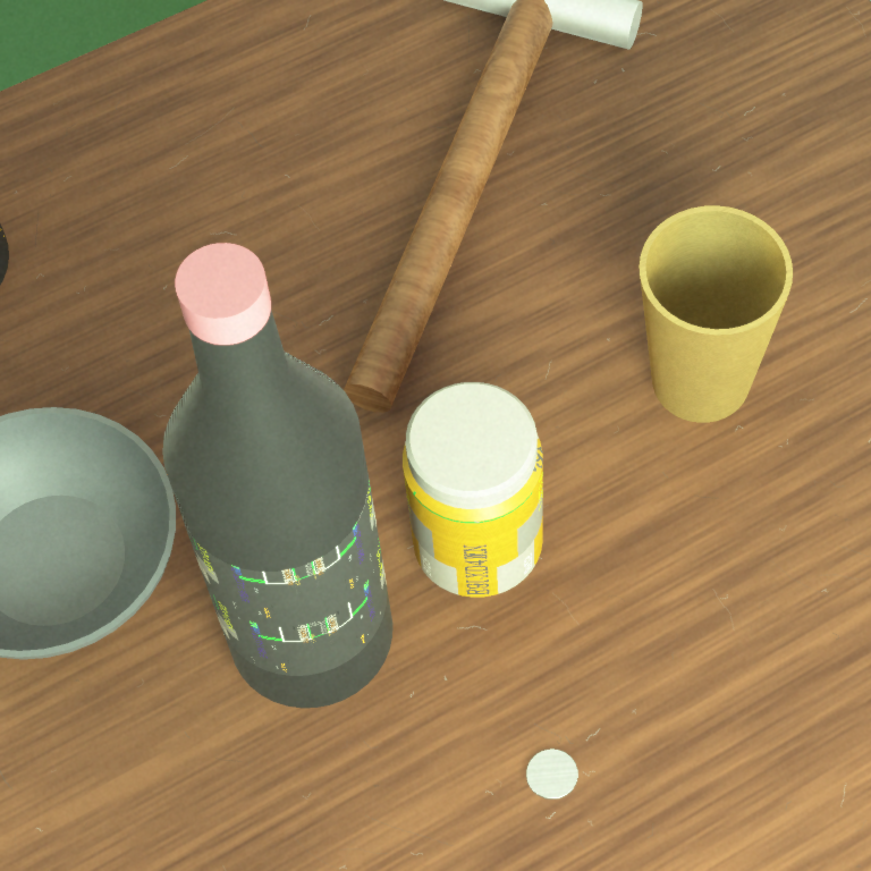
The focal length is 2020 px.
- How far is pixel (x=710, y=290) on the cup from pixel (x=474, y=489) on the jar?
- My estimate is 19 centimeters.
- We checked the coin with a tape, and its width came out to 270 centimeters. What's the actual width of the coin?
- 270 centimeters can't be right. It looks like about 2.3 centimeters.
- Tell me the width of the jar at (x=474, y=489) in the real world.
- About 5.9 centimeters across.
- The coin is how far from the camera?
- Maybe 90.9 centimeters.
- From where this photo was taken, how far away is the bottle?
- Estimated at 75.1 centimeters.
